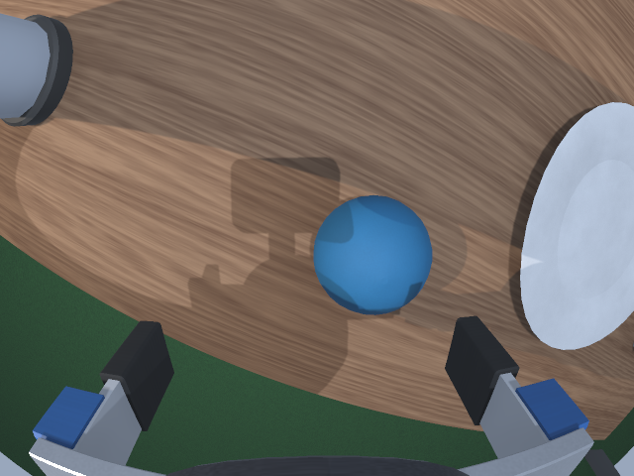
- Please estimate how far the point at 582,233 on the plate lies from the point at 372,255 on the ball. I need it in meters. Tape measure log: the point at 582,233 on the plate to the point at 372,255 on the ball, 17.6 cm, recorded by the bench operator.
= 0.176
